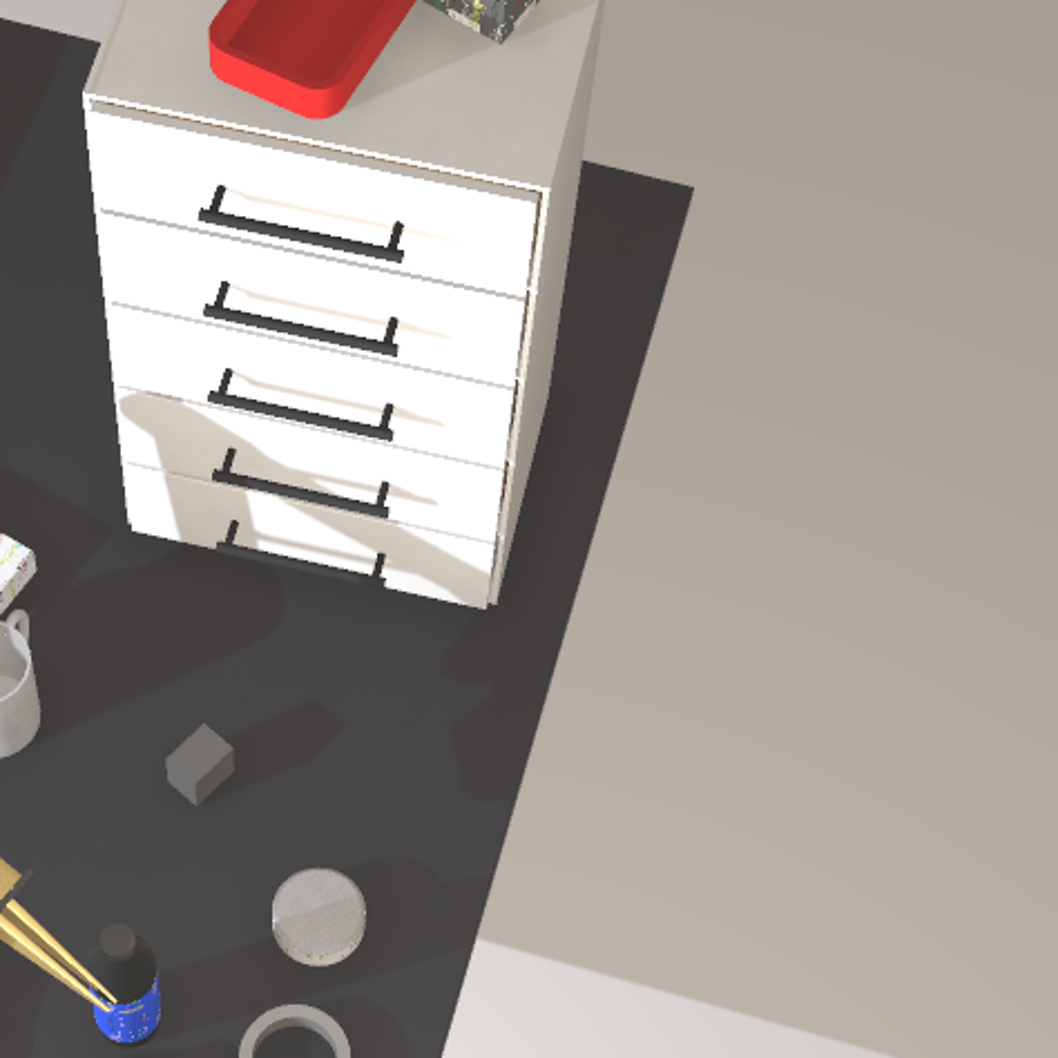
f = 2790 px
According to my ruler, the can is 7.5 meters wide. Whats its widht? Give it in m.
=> That 7.5 meters doesn't fit this picture. I'd estimate 0.08 meters.
